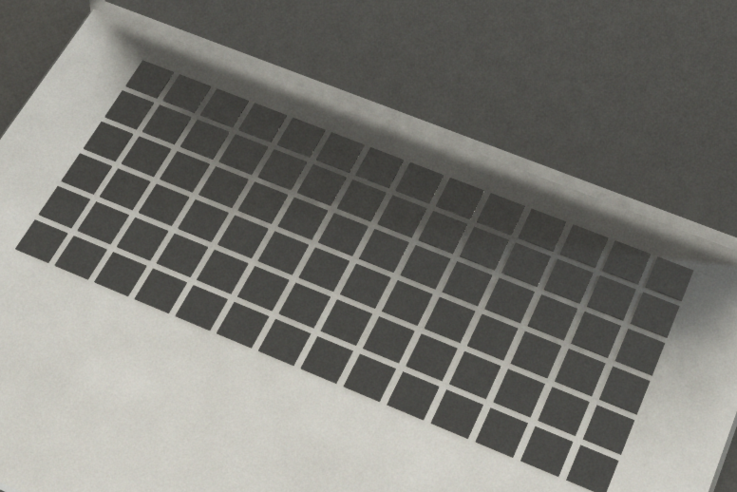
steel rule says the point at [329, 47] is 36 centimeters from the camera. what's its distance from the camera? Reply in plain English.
The depth is 36 centimeters.
